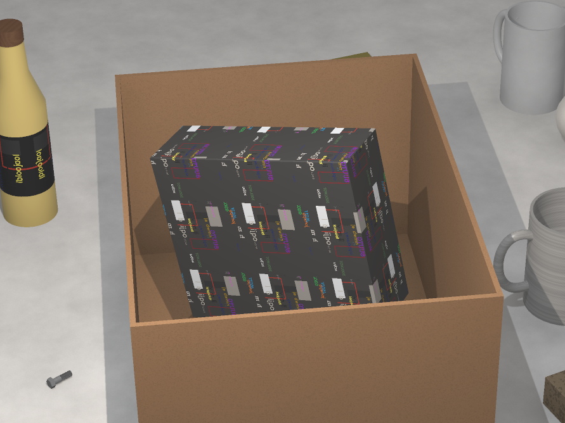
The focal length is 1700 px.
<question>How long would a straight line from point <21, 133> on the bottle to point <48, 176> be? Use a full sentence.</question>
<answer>Going straight from point <21, 133> on the bottle to point <48, 176> covers 0.2 feet.</answer>
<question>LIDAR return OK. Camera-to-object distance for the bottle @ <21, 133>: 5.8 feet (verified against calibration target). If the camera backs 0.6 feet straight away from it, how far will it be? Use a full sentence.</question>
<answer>That would be 6.4 feet.</answer>
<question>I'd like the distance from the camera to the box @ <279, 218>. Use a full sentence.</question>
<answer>The box @ <279, 218> sits 4.7 feet from the camera.</answer>
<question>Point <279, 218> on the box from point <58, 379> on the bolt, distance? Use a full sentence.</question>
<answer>Measured point to point, point <279, 218> on the box and point <58, 379> on the bolt are 1 foot apart.</answer>
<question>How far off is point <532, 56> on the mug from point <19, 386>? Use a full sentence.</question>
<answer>The Euclidean distance from point <532, 56> on the mug to point <19, 386> measures 2.4 feet.</answer>
